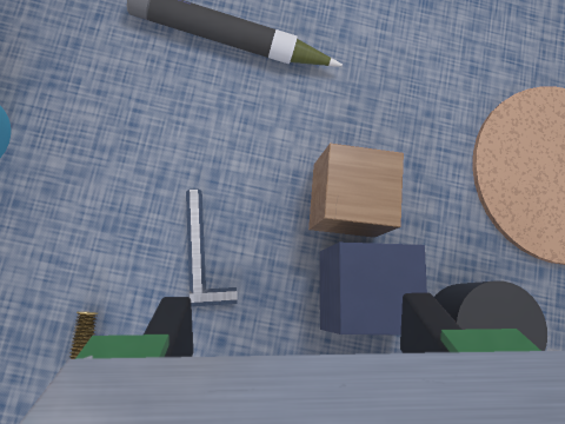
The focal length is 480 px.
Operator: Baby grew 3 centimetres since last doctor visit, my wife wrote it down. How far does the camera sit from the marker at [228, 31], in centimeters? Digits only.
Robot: 24.9
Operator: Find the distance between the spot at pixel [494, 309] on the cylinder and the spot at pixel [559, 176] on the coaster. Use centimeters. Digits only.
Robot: 10.1
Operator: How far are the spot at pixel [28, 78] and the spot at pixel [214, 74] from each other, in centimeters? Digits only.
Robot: 9.5
